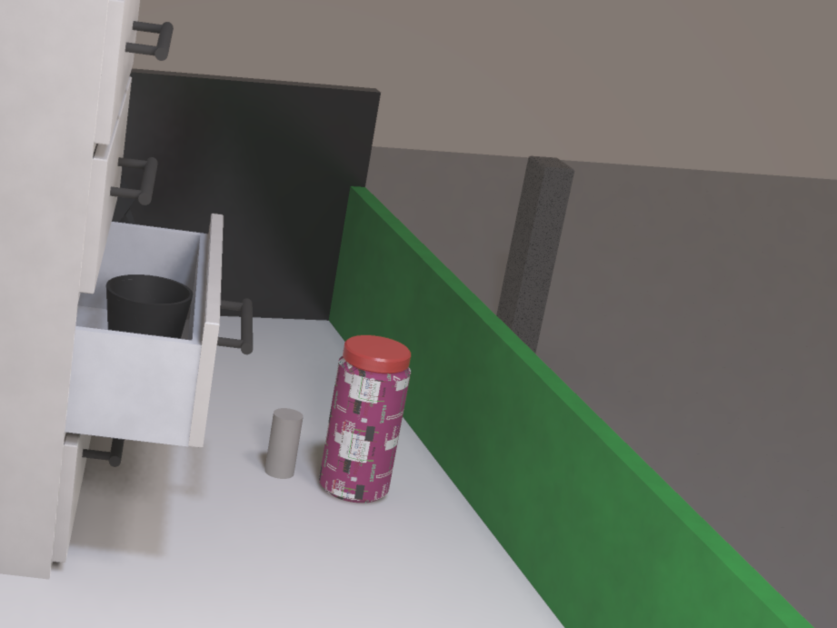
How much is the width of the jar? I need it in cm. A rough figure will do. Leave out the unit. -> 7
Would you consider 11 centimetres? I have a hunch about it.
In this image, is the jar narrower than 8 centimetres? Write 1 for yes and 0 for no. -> 1
